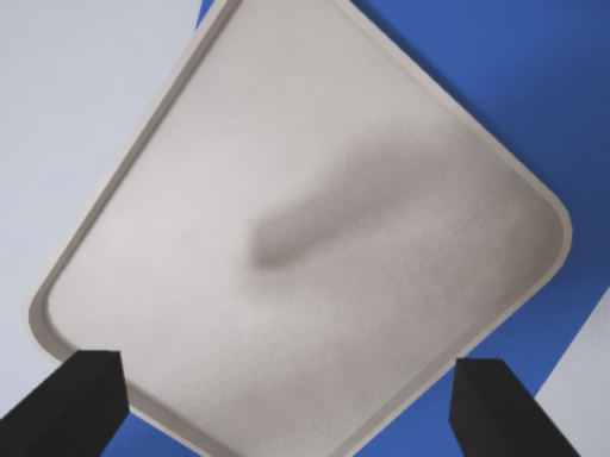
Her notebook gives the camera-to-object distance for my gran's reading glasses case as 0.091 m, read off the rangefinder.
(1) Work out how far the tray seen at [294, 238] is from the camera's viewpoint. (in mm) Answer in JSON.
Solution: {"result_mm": 167}
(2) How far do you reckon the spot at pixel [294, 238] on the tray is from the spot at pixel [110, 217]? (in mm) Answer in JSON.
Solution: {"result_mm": 88}
